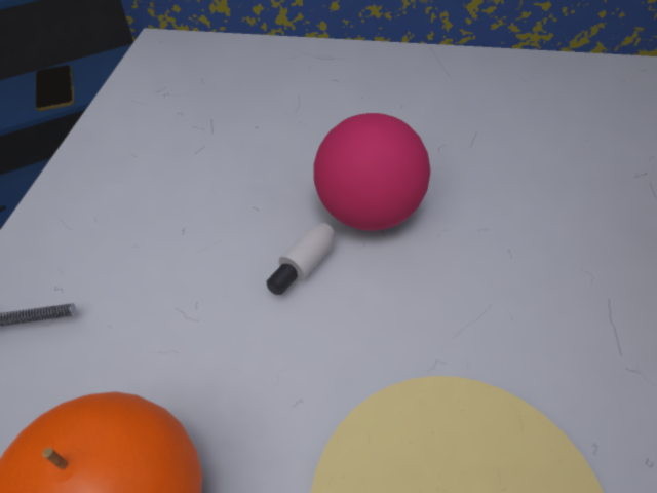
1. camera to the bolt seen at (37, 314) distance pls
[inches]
9.1 inches
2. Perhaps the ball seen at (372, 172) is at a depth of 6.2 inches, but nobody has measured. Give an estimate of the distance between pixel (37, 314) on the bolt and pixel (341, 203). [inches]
5.6 inches
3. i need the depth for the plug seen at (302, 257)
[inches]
9.5 inches
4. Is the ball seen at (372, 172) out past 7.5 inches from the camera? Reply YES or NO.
YES
